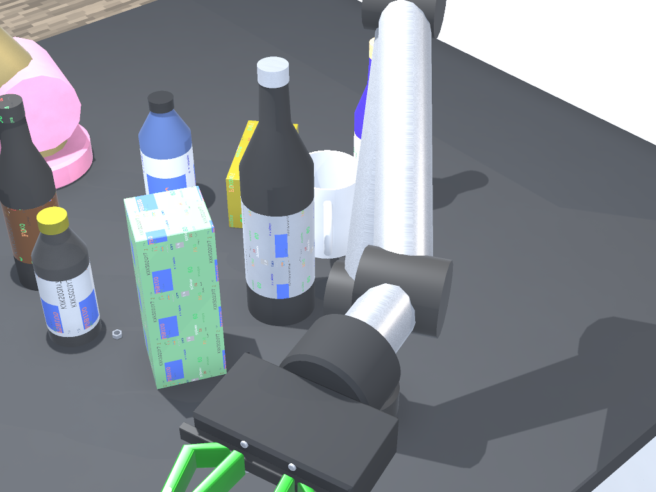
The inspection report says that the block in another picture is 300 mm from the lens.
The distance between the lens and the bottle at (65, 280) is 1046 mm.
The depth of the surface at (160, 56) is 1609 mm.
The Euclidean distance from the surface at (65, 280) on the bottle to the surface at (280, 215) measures 230 mm.
